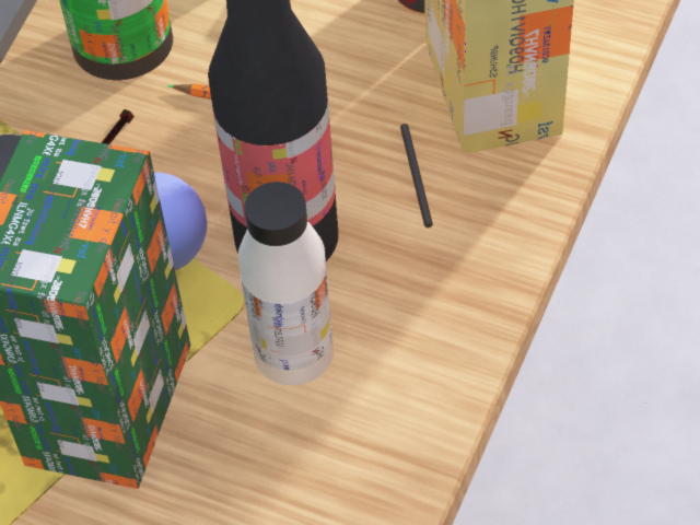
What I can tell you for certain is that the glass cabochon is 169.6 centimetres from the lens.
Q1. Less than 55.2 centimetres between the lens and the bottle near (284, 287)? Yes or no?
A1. No.

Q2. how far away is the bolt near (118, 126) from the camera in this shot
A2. About 103.3 centimetres.

